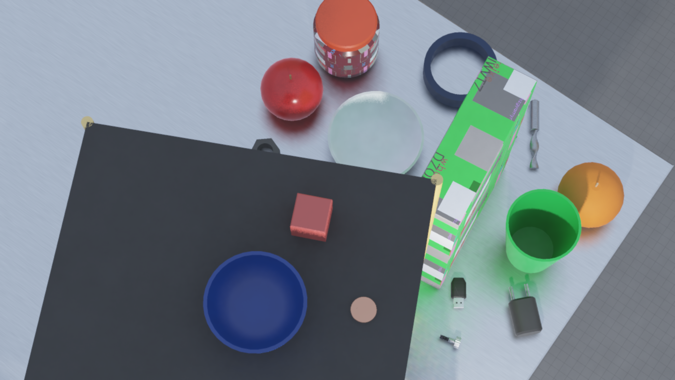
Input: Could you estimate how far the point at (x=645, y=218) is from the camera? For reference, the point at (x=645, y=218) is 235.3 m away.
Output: About 235.3 centimetres, going by the photo. Is 235.3 m a typo?
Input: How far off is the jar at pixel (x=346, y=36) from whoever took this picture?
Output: approx. 159.1 centimetres
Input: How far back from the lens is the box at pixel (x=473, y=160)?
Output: approx. 133.6 centimetres
